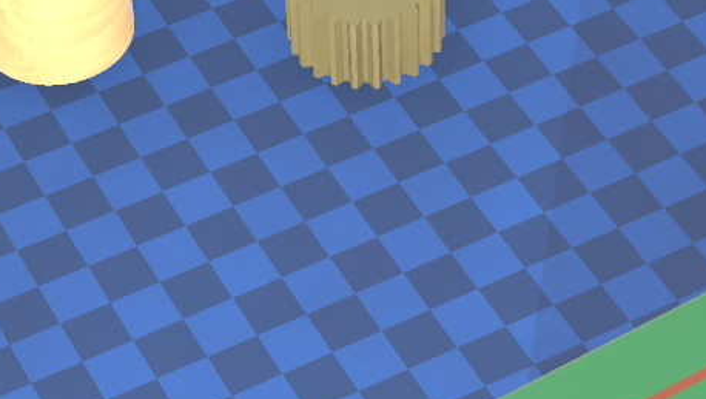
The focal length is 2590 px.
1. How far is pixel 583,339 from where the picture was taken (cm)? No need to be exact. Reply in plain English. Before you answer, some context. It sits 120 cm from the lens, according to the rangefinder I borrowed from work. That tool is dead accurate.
Relative to the camera, pixel 583,339 sits at a depth of 120 cm.
